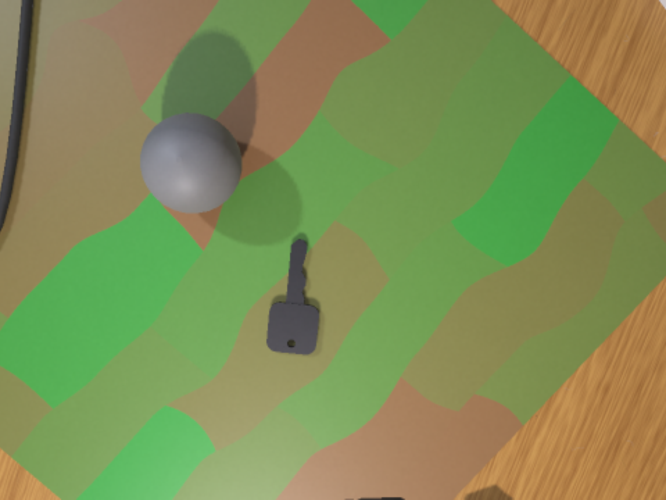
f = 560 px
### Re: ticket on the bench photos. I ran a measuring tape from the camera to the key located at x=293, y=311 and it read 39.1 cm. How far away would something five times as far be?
195.5 cm

